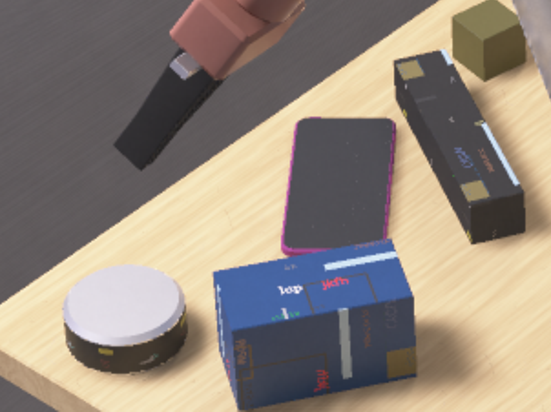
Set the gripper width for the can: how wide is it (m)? 0.08 metres
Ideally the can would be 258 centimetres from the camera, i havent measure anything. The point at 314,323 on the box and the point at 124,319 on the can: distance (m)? 0.14 metres
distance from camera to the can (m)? 2.71 metres
